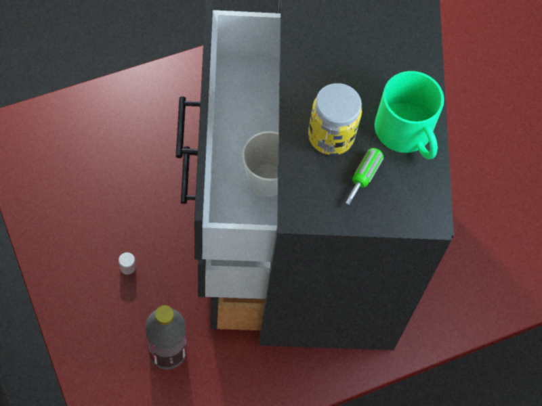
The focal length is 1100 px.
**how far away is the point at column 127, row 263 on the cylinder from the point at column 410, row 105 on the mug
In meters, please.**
0.66 meters.

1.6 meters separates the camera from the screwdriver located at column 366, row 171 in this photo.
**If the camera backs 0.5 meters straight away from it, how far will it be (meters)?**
2.1 meters.

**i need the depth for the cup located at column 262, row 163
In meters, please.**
1.8 meters.

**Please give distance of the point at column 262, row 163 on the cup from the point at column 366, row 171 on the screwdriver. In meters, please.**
0.25 meters.

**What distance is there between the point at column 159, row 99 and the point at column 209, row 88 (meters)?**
0.57 meters.

